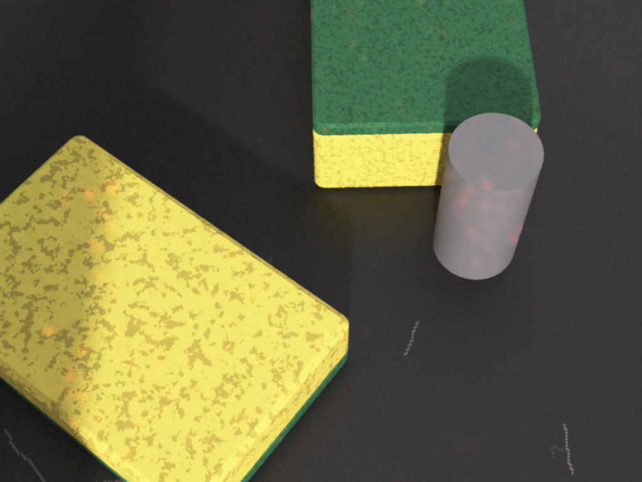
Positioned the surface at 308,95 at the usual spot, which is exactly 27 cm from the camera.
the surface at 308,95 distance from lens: 27 cm
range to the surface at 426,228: 25 cm
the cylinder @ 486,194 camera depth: 21 cm
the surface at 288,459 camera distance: 22 cm
